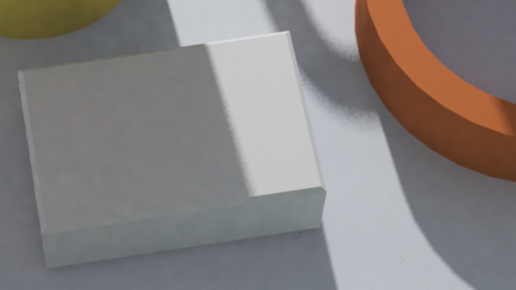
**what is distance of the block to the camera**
0.46 metres

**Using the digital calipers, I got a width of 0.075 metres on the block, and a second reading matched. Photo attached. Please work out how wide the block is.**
0.075 metres

